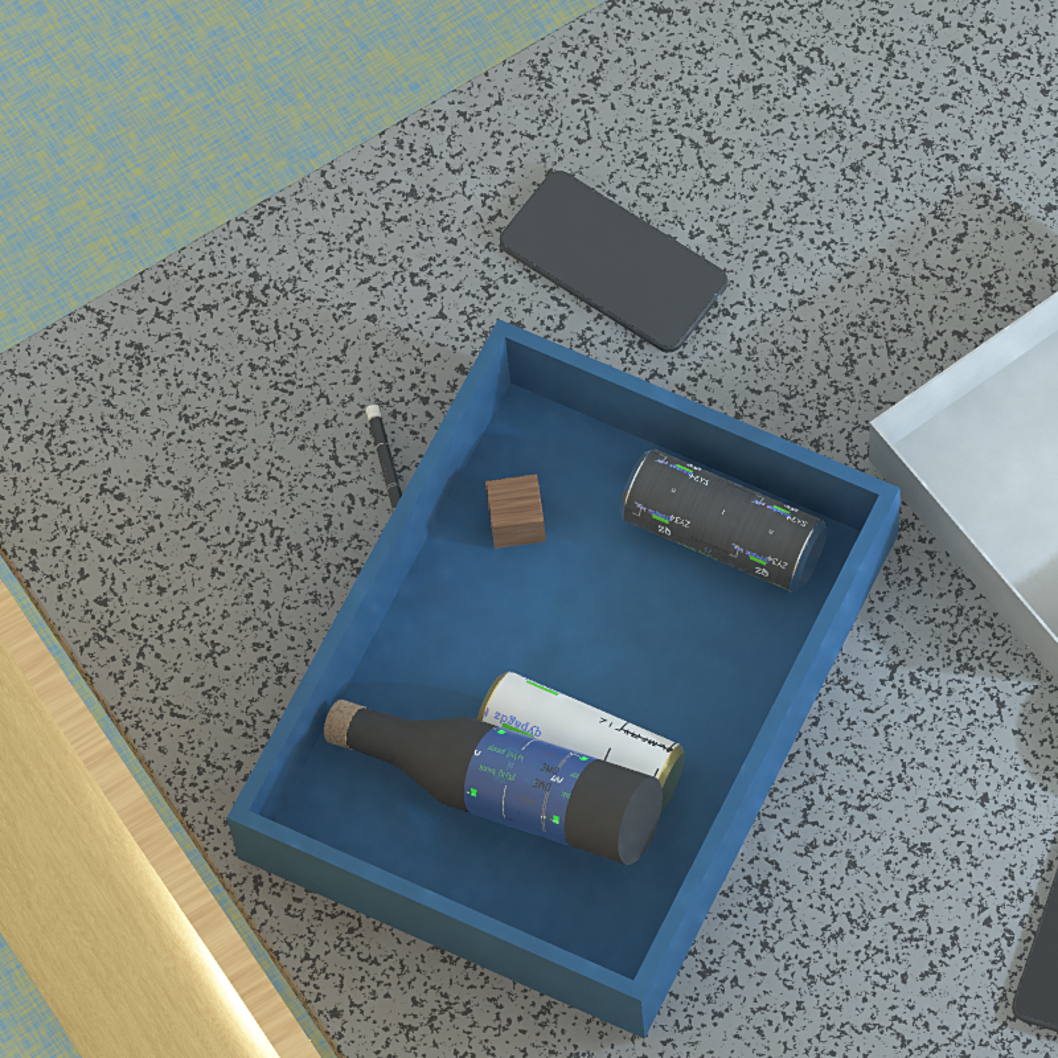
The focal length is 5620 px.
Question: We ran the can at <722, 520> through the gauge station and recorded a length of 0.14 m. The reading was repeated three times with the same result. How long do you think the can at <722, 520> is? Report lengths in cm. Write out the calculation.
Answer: True span = 14.0 cm (from the question)
Answer: 14.0 cm
